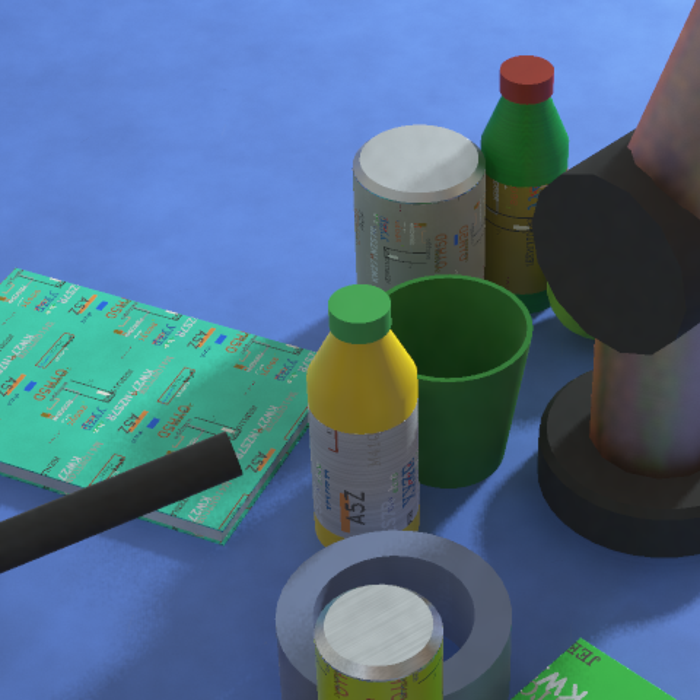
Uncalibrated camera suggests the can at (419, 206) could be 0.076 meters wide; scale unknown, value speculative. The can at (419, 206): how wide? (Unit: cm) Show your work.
Distance ≈ 115.2 cm
Opposite edges: (355, 208), (484, 208)
Apparent span = 484 − 355 = 129 px
Focal length ≈ 2080 px
True span = distance × apparent span / focal length = 115.2 × 129 / 2080 = 7.1 cm
